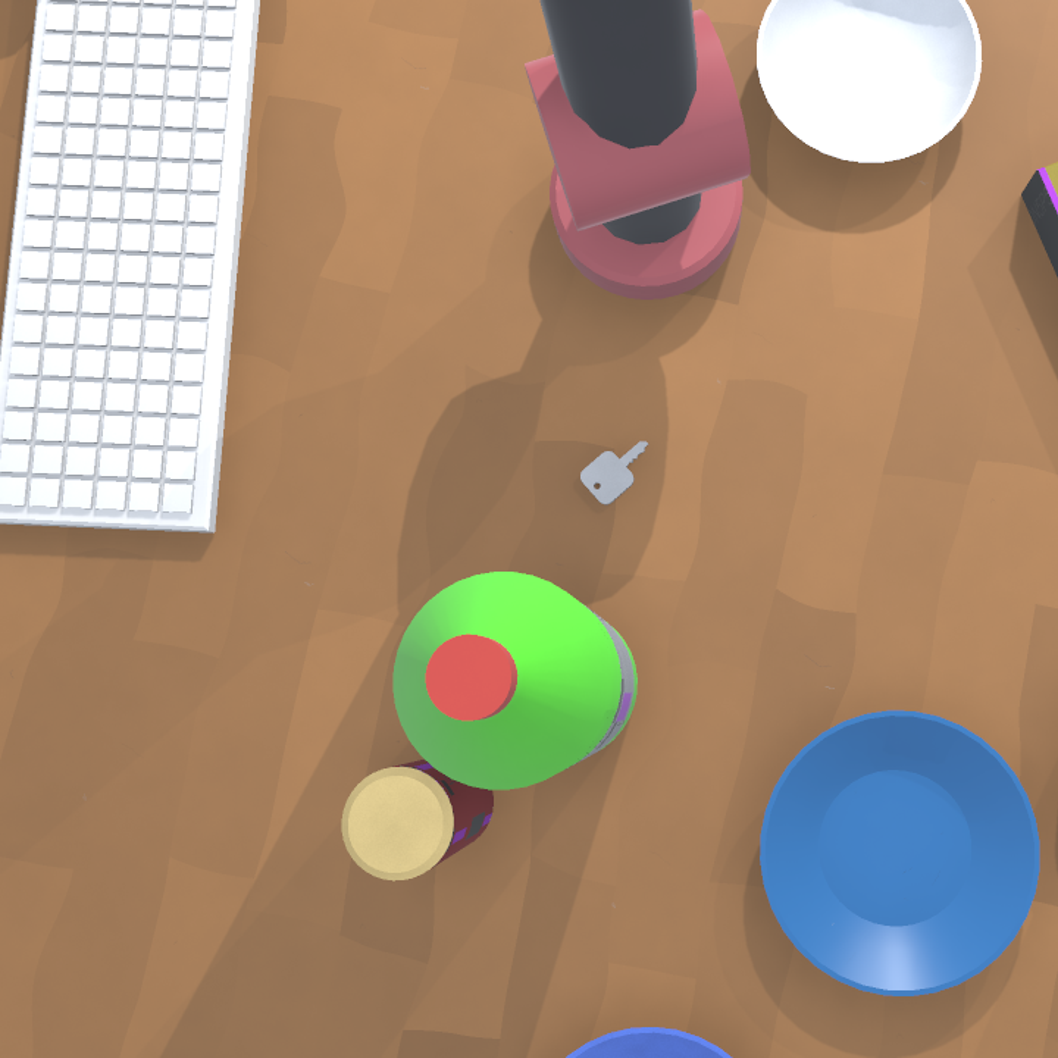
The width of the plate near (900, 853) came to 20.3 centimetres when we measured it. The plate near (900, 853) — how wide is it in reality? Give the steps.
Actual span ≈ 20.3 cm (given)
There's nothing to calculate: the width is 20.3 cm.
